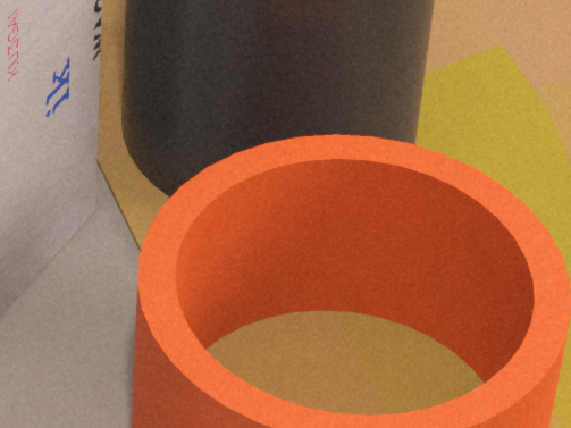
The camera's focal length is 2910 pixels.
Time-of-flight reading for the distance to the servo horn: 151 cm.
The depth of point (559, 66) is 74 cm.
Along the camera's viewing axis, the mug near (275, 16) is 65 cm out.
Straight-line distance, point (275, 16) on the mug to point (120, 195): 7 cm.
